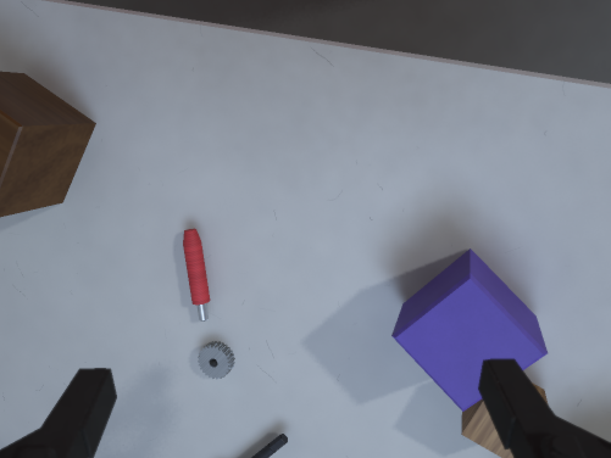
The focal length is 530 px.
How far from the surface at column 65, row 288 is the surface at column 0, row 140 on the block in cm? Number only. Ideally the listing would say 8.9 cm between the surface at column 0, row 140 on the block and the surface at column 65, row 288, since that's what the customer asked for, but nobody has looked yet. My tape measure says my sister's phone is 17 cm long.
11.2
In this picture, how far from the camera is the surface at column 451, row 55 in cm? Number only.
99.9
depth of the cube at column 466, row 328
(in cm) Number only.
22
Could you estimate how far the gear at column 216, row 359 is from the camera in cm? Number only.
30.2
